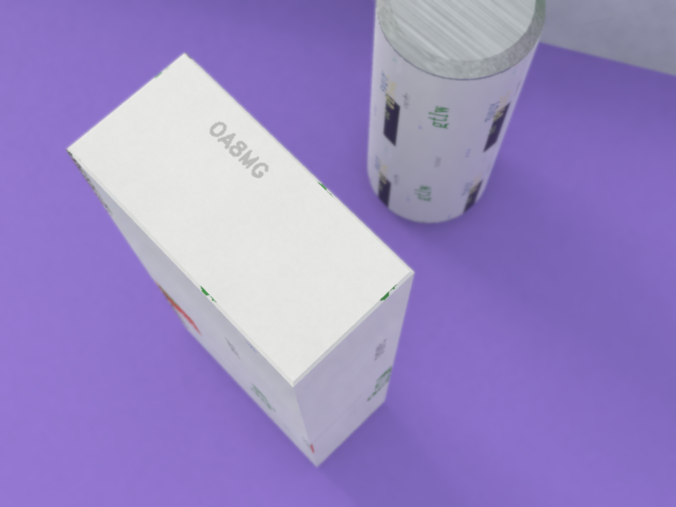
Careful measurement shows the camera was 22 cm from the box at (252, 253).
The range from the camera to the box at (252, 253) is 22 cm.
